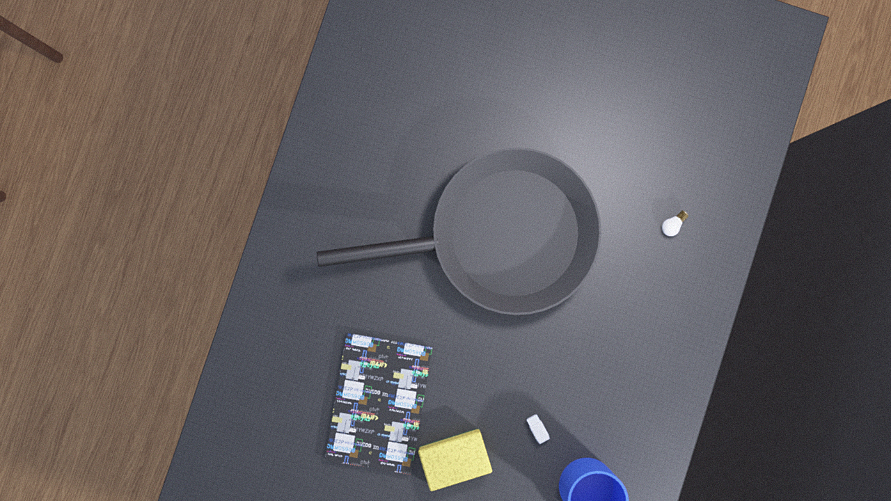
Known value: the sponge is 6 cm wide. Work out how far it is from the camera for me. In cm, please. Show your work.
Actual span = 6.0 cm (your figure)
Opposite edges: (448, 438), (461, 481)
Span in pixels = sqrt((461 - 448)^2 + (481 - 438)^2) = 45 px
Focal length ≈ 860 px
Depth = focal length * actual span / span in pixels = 860 * 6.0 / 45 = 114.7 cm
